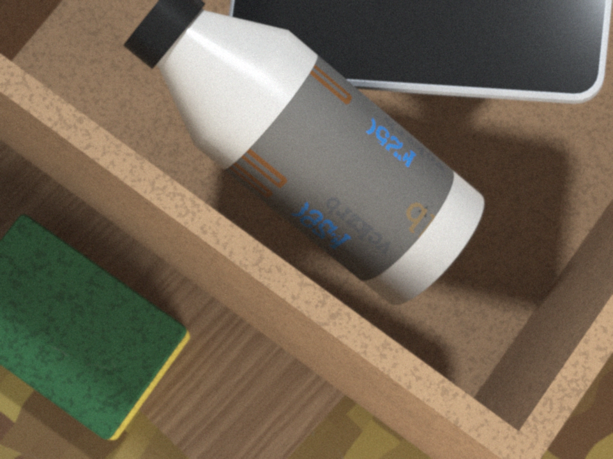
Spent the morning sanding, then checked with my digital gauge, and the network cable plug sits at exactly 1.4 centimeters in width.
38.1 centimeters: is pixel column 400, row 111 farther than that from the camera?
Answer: yes
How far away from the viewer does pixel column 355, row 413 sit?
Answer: 53.3 centimeters
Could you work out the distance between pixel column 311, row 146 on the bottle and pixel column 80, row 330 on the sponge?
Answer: 18 centimeters
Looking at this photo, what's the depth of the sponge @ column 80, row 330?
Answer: 51.1 centimeters
